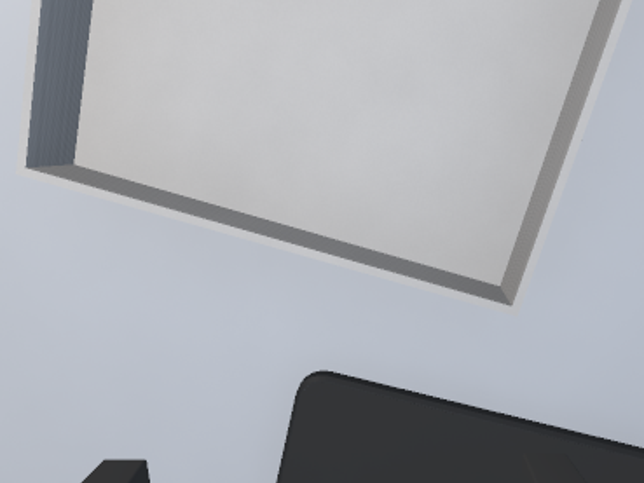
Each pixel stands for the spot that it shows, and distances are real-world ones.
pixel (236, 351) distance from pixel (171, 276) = 36 mm
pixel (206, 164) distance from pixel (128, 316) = 65 mm
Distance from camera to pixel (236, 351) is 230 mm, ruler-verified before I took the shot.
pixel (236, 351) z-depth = 230 mm
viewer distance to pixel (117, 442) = 244 mm
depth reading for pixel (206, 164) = 217 mm
